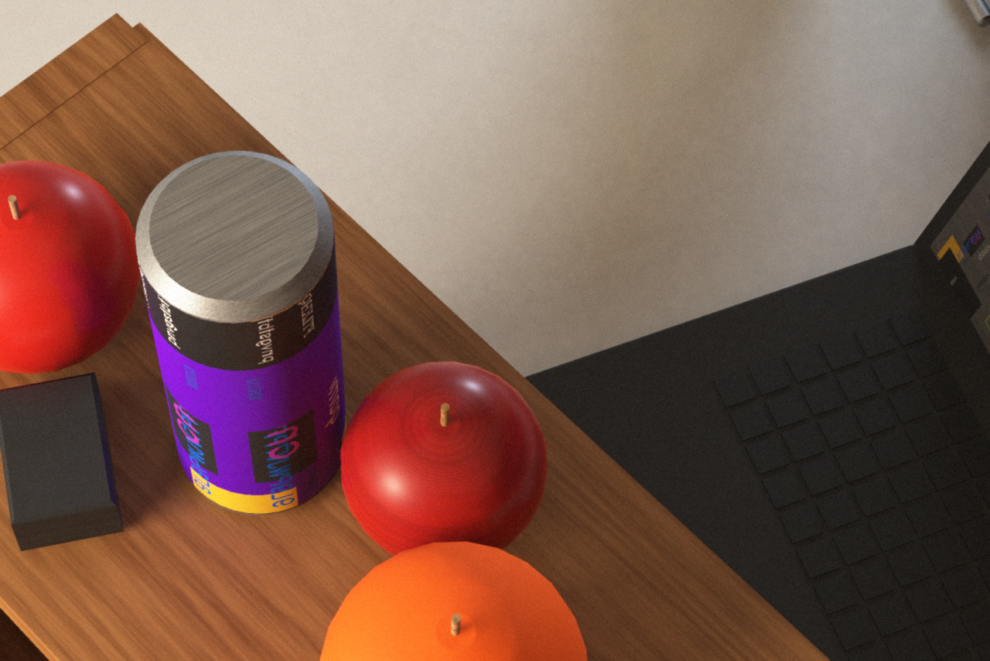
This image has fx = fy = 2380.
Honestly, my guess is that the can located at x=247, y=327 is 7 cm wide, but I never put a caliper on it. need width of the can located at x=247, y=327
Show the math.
Distance from the camera ≈ 66.3 cm
Edge pixels: (156, 346), (339, 319)
Size in the image = √((339 − 156)² + (346 − 319)²) = 185 px
Real size = distance from the camera × size in the image / focal length = 66.3 × 185 / 2380 = 5.2 cm
